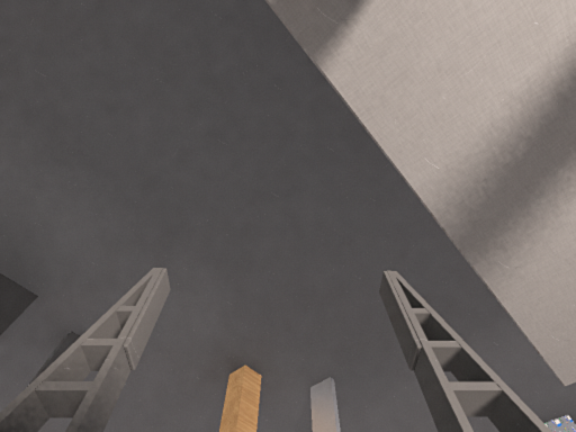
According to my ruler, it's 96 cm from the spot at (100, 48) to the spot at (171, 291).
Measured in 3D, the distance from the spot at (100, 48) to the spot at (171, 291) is 96 cm.
